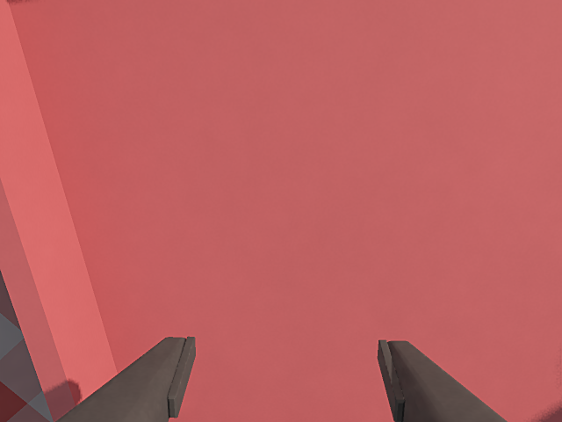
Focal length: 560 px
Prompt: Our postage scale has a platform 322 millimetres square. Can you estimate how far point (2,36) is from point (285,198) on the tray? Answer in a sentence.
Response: Point (285,198) on the tray and point (2,36) are 79 millimetres apart.

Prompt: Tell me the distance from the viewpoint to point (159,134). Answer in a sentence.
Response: The distance between the lens and point (159,134) is 145 millimetres.

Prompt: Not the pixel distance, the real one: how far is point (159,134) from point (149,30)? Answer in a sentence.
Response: In the real scene, point (159,134) and point (149,30) are separated by 26 millimetres, point to point.

